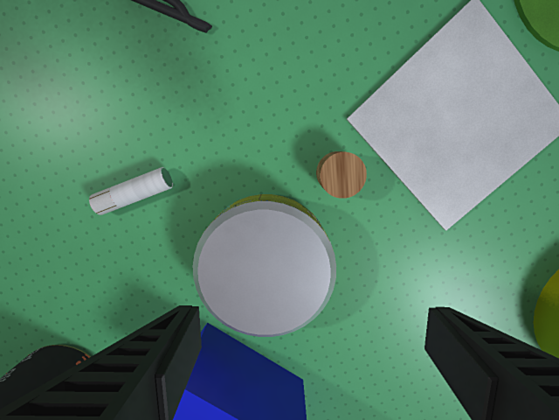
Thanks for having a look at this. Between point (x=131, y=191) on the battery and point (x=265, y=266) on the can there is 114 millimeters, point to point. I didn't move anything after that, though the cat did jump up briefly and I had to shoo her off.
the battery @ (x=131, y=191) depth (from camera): 238 millimeters
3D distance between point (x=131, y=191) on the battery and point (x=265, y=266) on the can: 114 millimeters
